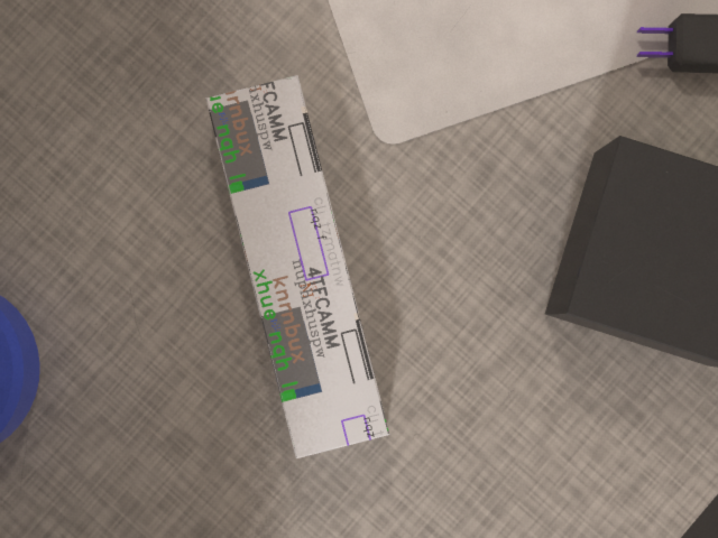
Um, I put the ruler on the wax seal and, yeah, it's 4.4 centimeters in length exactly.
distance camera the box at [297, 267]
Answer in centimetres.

The range from the camera to the box at [297, 267] is 51.2 centimetres.

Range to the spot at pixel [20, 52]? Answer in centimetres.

Measured from the camera, the spot at pixel [20, 52] is 55.6 centimetres away.

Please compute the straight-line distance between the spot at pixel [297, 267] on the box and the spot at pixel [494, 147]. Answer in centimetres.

Between the spot at pixel [297, 267] on the box and the spot at pixel [494, 147], the distance is 12.7 centimetres.

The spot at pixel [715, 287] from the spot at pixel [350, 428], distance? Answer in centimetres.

A string stretched from the spot at pixel [715, 287] to the spot at pixel [350, 428] would measure 18.7 centimetres.

